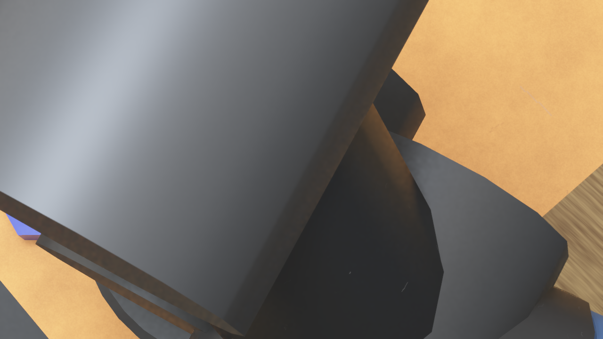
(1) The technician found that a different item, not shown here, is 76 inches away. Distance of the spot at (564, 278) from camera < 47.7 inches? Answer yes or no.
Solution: no
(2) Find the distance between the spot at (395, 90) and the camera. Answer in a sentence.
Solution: It's roughly 20.5 inches from the lens.
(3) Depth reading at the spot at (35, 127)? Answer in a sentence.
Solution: The camera is 13.1 inches from the spot at (35, 127).
